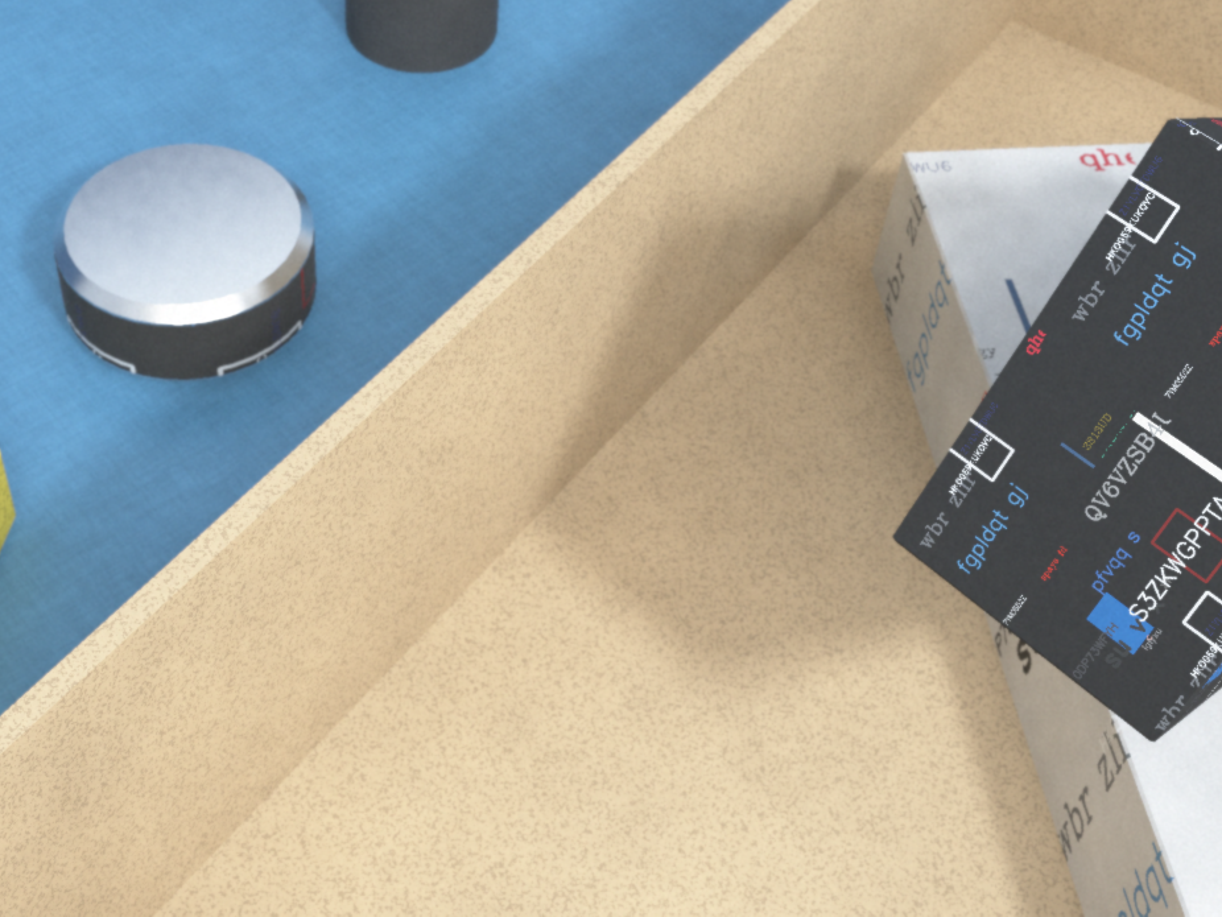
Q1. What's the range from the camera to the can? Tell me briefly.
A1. The distance between the lens and the can is 0.587 m.

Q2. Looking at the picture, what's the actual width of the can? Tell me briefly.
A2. The span of the can from edge to edge is 0.082 m.

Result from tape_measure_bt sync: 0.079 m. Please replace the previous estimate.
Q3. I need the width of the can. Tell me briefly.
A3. Measured across, the can comes to 0.079 m.

